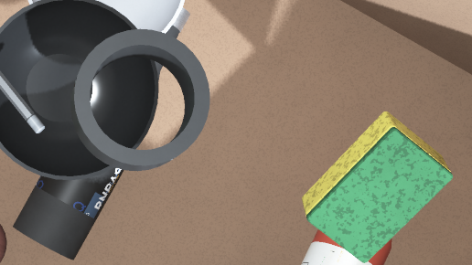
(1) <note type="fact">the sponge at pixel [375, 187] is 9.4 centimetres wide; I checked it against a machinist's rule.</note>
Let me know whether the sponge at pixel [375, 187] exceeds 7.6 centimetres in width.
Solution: Yes.
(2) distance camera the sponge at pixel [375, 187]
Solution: Around 114.8 centimetres.
